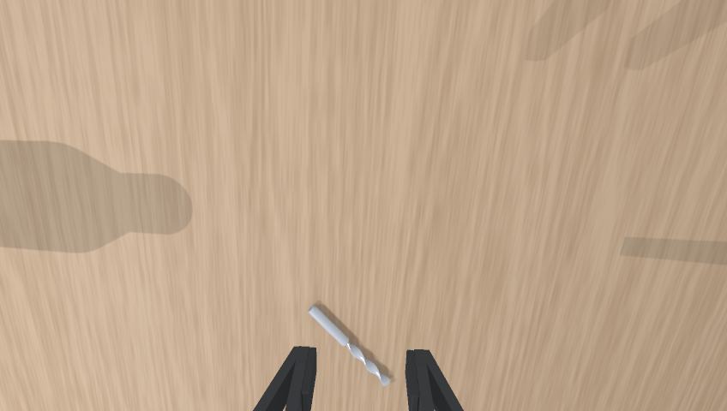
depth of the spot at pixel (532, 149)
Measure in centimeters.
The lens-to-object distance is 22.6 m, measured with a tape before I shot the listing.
Roughly 22.6 cm. The 22.6 m figure must have the wrong number or unit.
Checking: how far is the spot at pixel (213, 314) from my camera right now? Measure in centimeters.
Around 27.4 cm.
